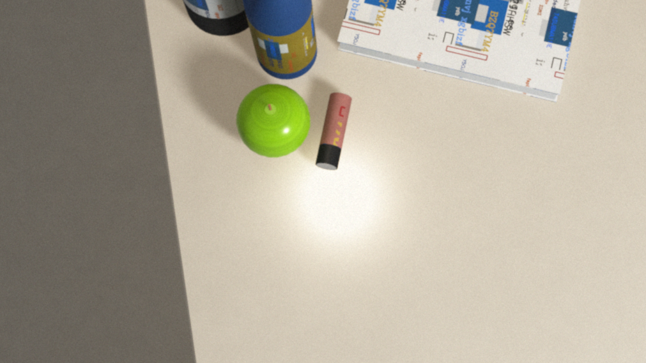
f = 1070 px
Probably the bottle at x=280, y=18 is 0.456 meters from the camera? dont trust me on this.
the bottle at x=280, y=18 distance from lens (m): 0.895
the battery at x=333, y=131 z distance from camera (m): 0.979
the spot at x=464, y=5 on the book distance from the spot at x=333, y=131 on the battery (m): 0.177
